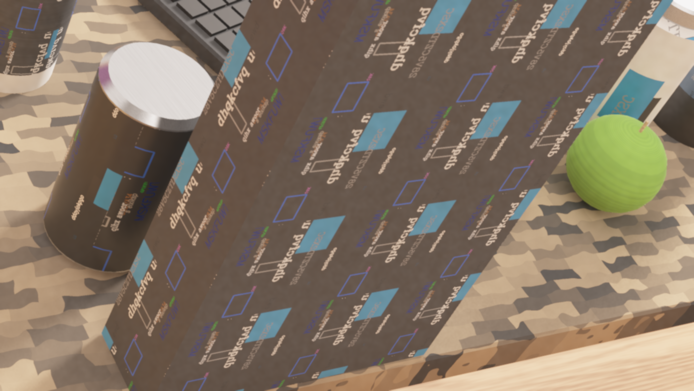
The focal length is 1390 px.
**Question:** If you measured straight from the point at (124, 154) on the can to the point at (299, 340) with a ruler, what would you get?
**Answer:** 0.136 m

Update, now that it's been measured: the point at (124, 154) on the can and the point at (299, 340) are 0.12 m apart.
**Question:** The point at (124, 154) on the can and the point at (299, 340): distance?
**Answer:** 0.12 m

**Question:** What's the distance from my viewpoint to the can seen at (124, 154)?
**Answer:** 0.636 m

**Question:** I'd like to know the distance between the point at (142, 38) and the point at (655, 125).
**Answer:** 0.384 m

